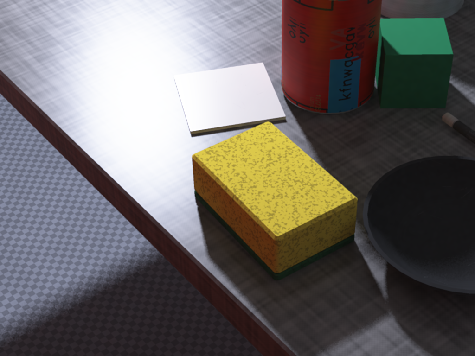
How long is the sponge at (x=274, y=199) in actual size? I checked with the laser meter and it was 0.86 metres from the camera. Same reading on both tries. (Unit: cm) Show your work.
Depth ≈ 86.0 cm, as given
Opposite edges: (222, 141), (329, 253)
Size in pixels = sqrt((329 - 222)^2 + (253 - 141)^2) = 155 px
Focal length ≈ 970 px
True size = depth * size in pixels / focal length = 86.0 * 155 / 970 = 13.7 cm
